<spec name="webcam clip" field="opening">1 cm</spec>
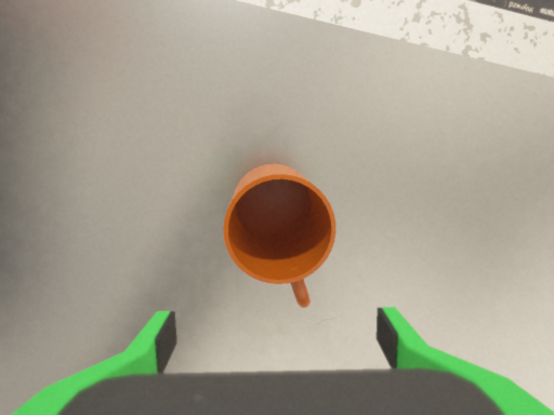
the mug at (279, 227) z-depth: 34.3 cm
